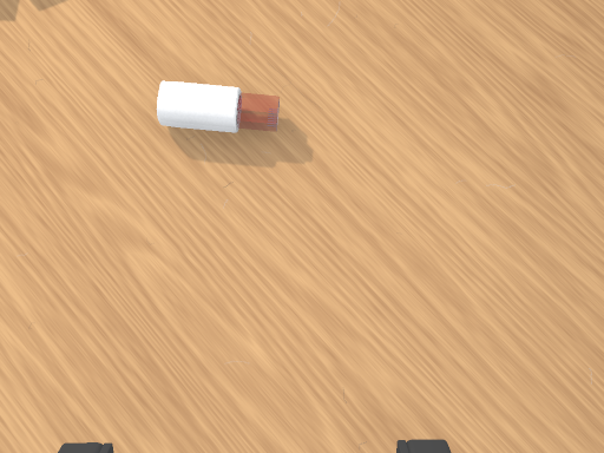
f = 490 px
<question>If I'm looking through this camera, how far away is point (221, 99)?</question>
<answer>17.9 centimeters</answer>
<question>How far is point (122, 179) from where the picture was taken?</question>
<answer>18.5 centimeters</answer>
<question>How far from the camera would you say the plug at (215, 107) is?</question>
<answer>17.8 centimeters</answer>
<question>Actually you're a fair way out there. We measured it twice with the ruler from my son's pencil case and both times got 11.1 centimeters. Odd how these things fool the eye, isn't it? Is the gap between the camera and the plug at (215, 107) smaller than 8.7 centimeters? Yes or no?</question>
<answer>No</answer>
